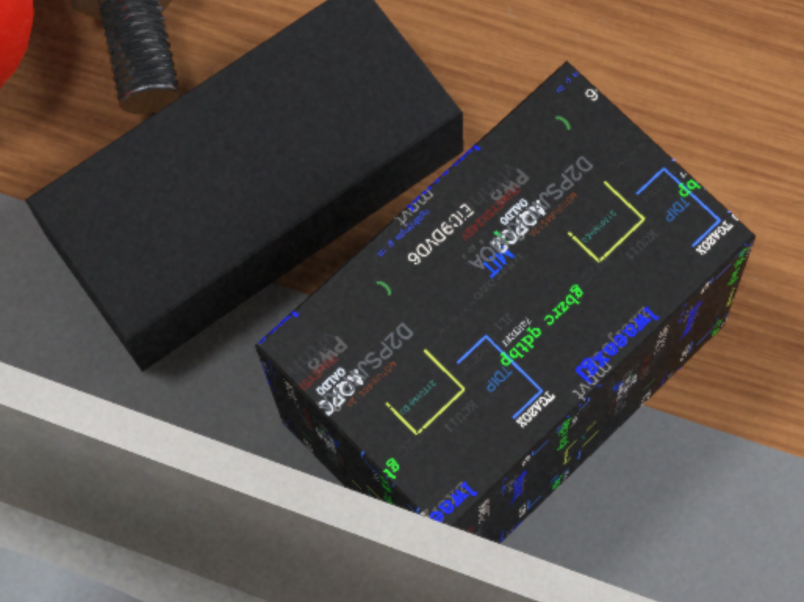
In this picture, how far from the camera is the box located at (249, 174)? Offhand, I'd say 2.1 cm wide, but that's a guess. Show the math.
Physical span ≈ 6.2 cm
Opposite edges: (195, 88), (310, 256)
Apparent span = √((310 − 195)² + (256 − 88)²) = 204 px
Focal length ≈ 2230 px
Depth = focal length × physical span ÷ apparent span = 2230 × 6.2 ÷ 204 = 67.8 cm
